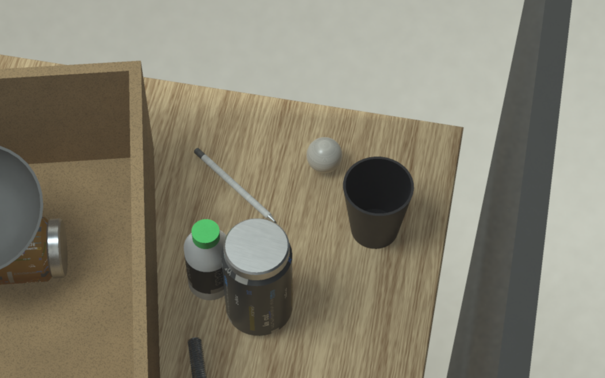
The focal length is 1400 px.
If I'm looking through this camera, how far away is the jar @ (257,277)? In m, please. 1.4 meters
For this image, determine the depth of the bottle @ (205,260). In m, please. 1.5 meters
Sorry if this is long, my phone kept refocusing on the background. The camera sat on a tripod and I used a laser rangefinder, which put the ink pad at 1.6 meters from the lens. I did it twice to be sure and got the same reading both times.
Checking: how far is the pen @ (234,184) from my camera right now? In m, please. 1.7 meters
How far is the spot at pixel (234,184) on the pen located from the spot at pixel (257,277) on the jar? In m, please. 0.2 meters
